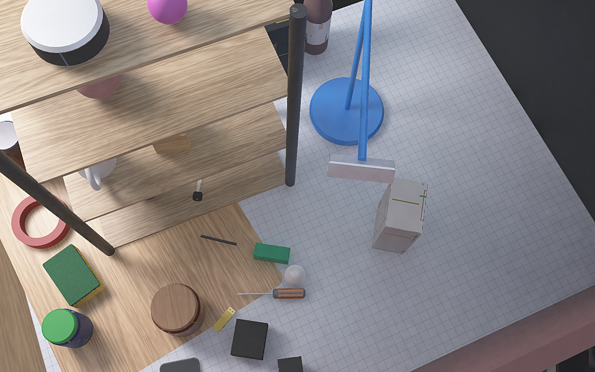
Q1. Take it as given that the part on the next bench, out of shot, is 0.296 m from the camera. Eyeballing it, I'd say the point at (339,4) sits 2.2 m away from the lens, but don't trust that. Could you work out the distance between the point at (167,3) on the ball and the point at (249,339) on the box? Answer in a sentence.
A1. The 3D distance between the point at (167,3) on the ball and the point at (249,339) on the box comes to 0.635 m.

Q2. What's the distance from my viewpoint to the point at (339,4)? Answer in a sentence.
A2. Seen from the camera, the point at (339,4) lies at a depth of 1.82 m.

